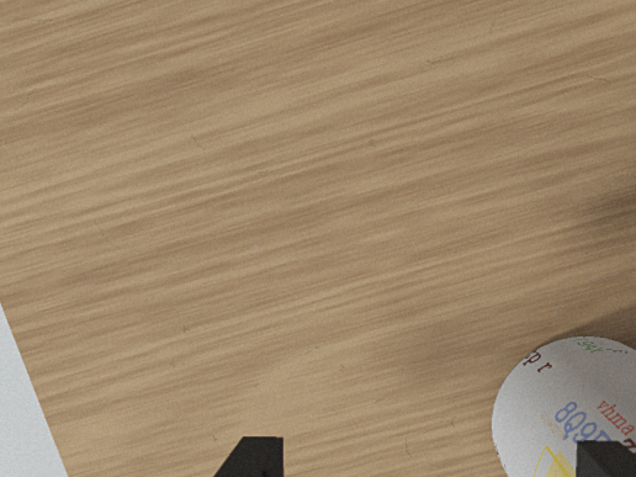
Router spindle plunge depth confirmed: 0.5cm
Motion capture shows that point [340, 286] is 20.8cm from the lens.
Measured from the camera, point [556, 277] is 19.9cm away.
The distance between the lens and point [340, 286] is 20.8cm.
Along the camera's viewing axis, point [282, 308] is 21.1cm out.
